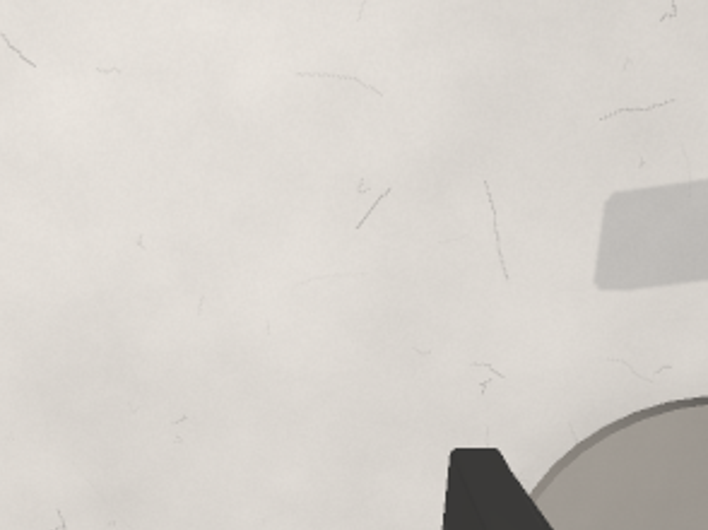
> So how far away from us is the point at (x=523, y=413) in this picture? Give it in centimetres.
20.1 cm.
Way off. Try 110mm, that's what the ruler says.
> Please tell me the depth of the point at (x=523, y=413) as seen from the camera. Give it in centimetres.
11 cm.
